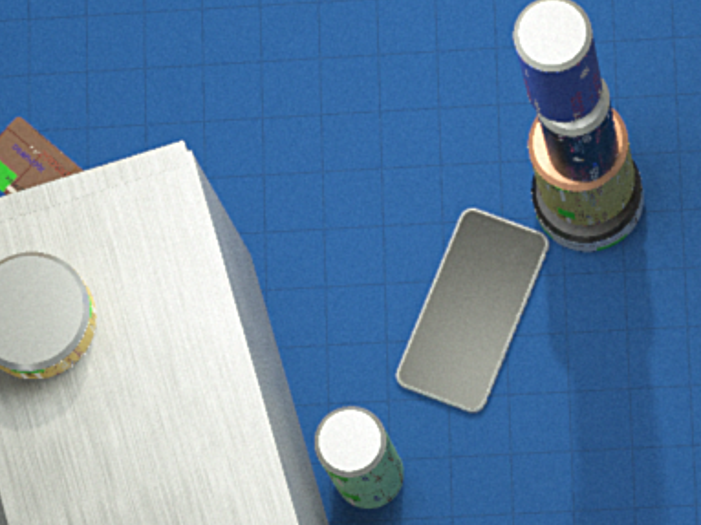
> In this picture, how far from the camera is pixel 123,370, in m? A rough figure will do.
2.8 meters
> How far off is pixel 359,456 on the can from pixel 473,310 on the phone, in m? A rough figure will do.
0.2 meters
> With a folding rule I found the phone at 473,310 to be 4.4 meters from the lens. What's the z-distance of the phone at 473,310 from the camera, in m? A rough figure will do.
4.4 meters
